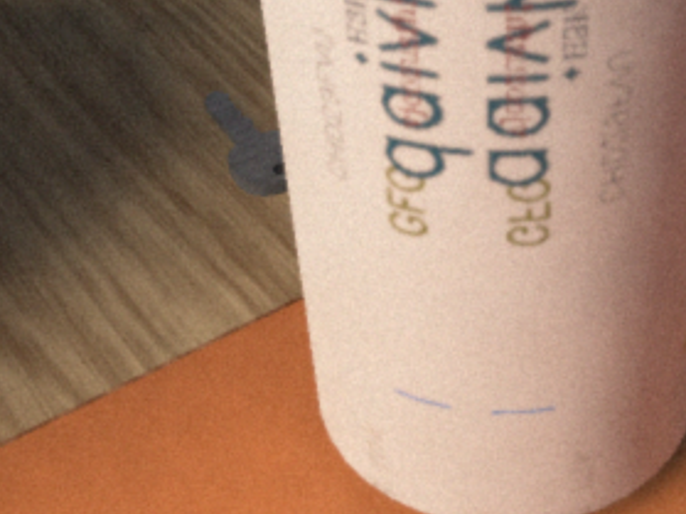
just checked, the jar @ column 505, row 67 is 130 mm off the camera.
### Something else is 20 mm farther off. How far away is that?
150 mm.

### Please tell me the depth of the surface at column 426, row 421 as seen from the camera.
169 mm.

